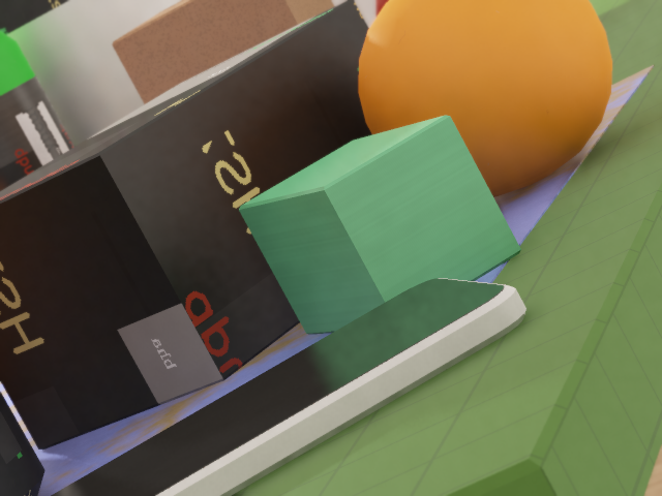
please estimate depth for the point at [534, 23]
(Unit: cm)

73

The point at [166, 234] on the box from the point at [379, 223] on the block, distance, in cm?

8

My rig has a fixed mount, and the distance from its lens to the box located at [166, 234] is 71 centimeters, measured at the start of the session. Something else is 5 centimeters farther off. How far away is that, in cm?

76

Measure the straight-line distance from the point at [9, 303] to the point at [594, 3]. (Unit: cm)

51

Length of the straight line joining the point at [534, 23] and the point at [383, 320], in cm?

14

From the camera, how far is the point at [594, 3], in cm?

119

